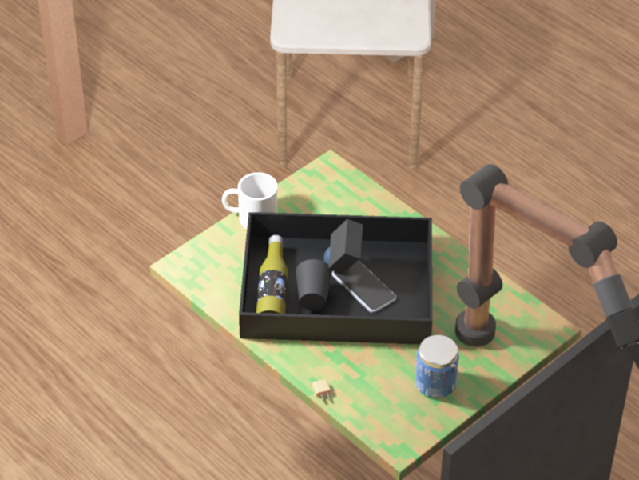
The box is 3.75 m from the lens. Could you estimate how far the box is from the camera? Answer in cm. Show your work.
Depth ≈ 375.0 cm (from the question)
No estimate is needed, so the answer is 375.0 cm.
